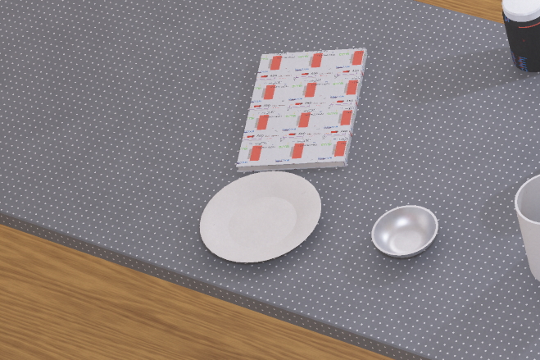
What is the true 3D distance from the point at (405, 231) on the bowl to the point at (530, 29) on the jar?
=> 0.33 meters
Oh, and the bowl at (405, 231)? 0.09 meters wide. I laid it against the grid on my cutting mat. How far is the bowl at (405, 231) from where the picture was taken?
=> 3.63 meters
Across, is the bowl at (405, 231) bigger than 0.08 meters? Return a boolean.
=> True
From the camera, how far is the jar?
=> 3.75 meters
